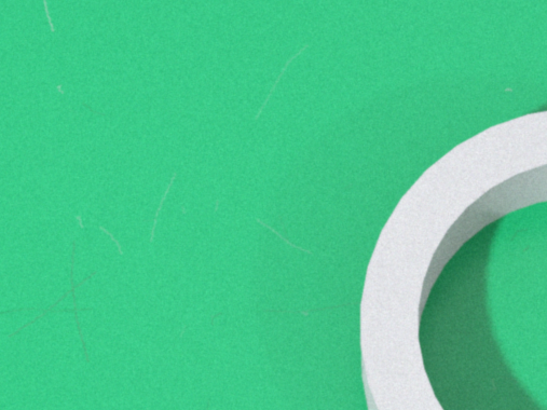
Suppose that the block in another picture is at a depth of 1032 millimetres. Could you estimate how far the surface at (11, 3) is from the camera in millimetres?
553 millimetres

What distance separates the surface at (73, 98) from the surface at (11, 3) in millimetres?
29 millimetres

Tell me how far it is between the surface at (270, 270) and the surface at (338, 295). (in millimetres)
17 millimetres

